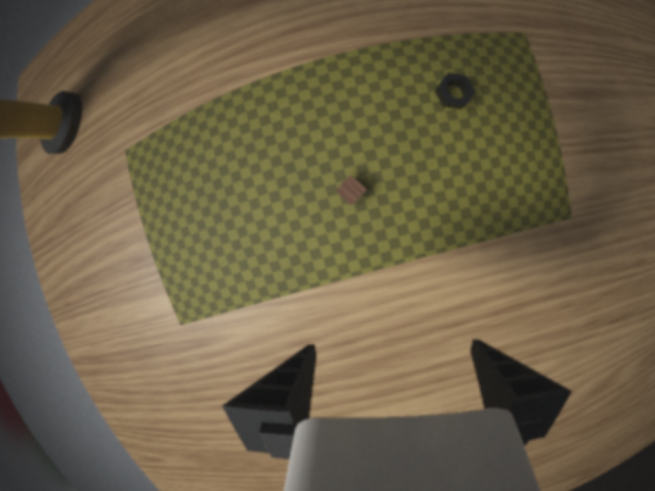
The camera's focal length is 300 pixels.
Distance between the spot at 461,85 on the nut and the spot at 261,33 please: I'd say 8.3 in.
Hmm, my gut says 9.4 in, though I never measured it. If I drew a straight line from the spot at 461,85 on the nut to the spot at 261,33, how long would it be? Straight line: 8.3 in.
